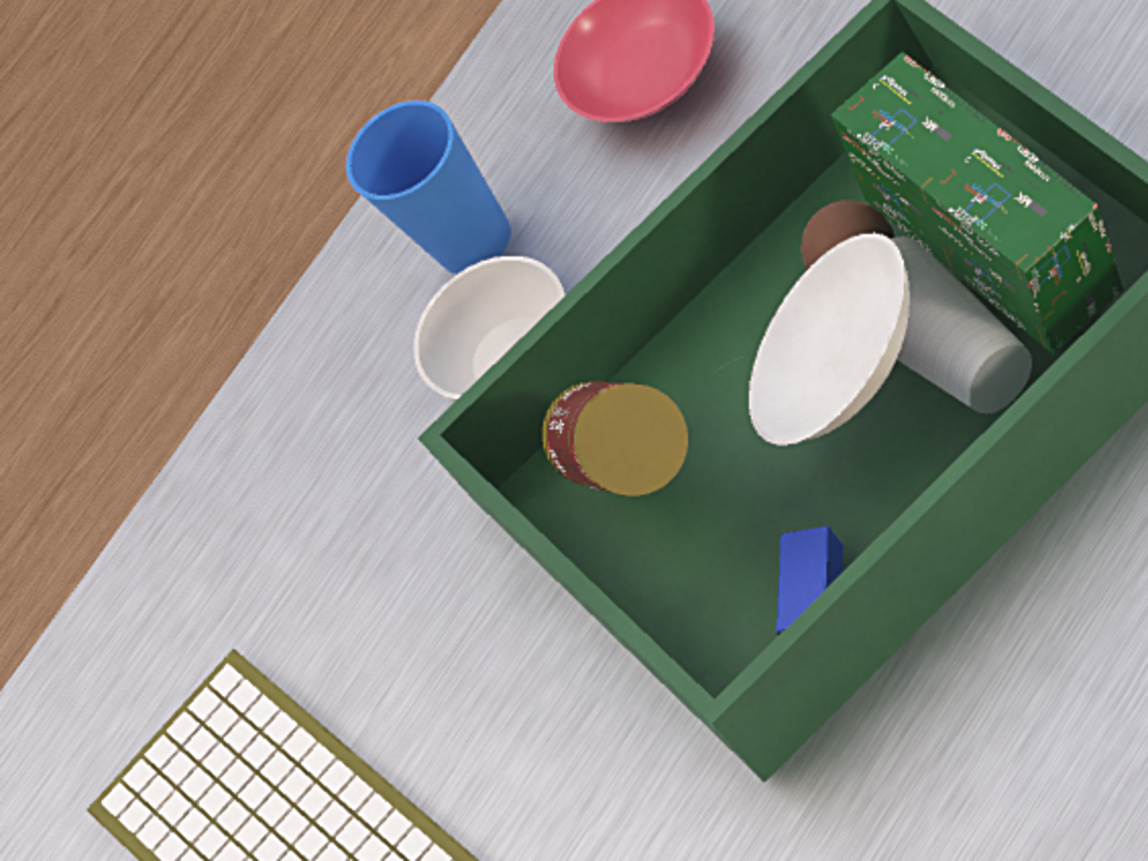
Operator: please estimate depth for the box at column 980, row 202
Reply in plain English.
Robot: 2.15 metres.
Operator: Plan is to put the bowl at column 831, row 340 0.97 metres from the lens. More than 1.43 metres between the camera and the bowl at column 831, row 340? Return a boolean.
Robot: True
